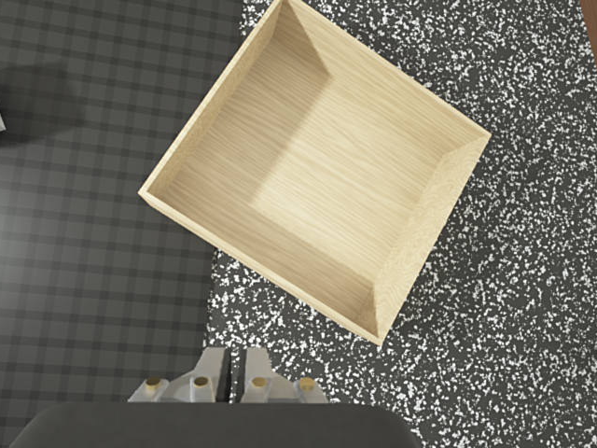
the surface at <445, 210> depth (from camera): 11 inches
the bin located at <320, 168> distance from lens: 13 inches
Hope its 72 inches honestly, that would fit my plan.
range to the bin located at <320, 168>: 13 inches
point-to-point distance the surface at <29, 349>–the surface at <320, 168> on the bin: 11 inches
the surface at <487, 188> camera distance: 15 inches
